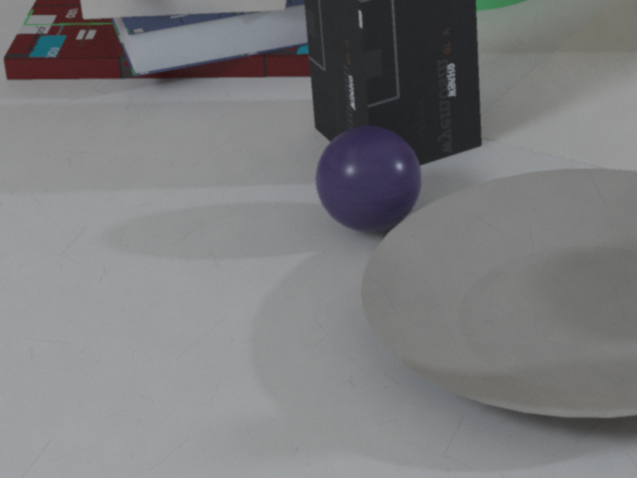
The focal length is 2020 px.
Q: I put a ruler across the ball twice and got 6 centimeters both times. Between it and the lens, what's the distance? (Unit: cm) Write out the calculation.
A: Physical size = 6.0 cm (as stated)
Opposite edges: (331, 141), (405, 216)
Size in pixels = sqrt((405 - 331)^2 + (216 - 141)^2) = 105 px
Distance from the camera = focal length * physical size / size in pixels = 2020 * 6.0 / 105 = 115.4 cm
